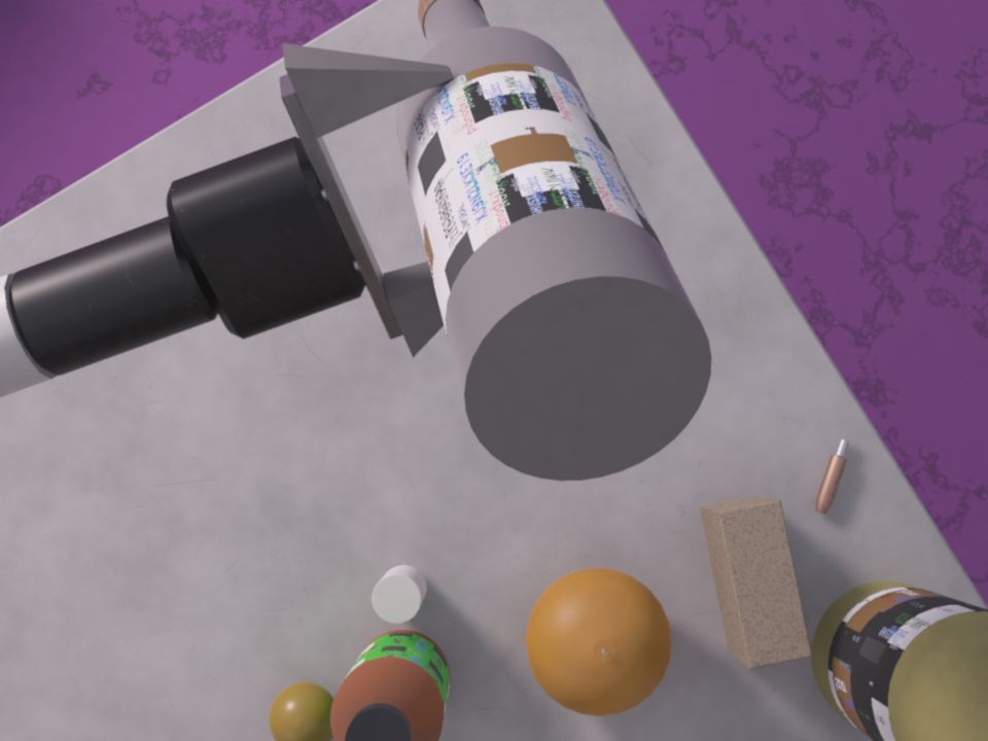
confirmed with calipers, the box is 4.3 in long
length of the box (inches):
4.3
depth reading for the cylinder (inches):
35.1
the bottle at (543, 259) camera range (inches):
18.9
